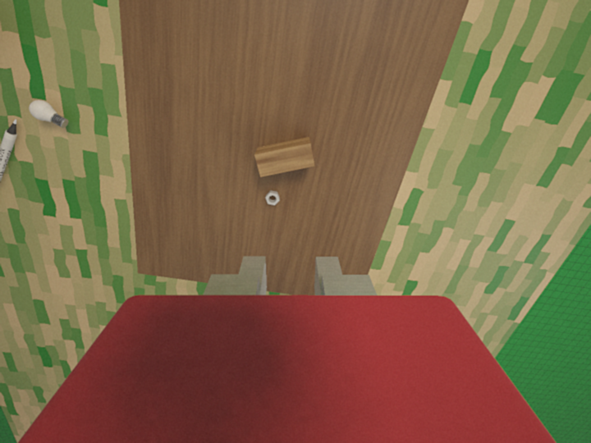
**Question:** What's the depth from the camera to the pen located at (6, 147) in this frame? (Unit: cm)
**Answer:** 35.8 cm.

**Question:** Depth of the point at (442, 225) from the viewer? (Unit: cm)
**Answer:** 42.3 cm.

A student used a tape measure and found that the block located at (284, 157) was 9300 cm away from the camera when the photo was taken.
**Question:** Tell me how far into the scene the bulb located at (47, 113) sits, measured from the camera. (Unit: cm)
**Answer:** 33.3 cm.

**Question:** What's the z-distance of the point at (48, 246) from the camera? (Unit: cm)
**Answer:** 43.3 cm.

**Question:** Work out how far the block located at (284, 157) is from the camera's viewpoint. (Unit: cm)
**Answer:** 9300 cm can't be right. It looks like about 34 cm.

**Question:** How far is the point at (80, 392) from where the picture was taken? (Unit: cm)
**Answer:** 7.1 cm.

